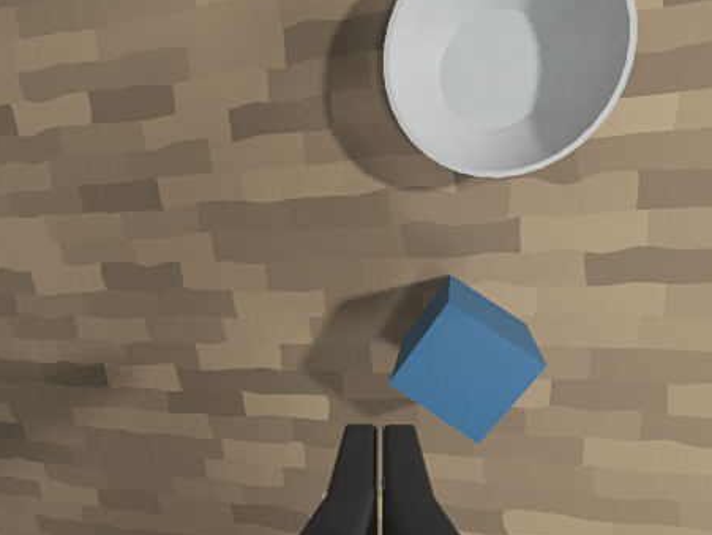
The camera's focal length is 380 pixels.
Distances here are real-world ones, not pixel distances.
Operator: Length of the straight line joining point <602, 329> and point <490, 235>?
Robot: 92 millimeters
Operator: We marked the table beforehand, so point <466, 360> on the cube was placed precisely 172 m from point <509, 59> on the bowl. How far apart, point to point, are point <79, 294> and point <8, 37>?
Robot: 201 millimeters
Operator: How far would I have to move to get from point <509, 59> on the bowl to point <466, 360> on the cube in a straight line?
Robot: It looks closer to 172 millimeters, so I'd double-check that 172 m.
